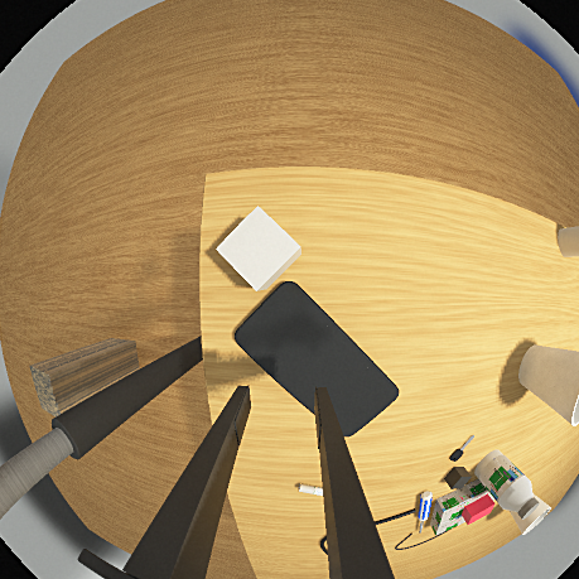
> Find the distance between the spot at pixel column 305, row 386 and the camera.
197 millimeters.
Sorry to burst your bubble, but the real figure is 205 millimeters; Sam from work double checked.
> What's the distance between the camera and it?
205 millimeters.
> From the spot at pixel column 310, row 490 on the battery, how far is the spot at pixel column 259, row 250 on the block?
276 millimeters.
